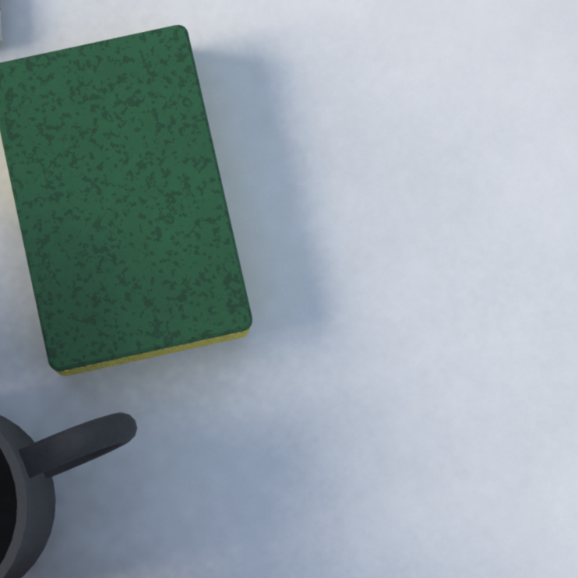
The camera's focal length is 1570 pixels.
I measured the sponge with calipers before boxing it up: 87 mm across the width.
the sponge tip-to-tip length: 136 mm
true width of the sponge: 87 mm
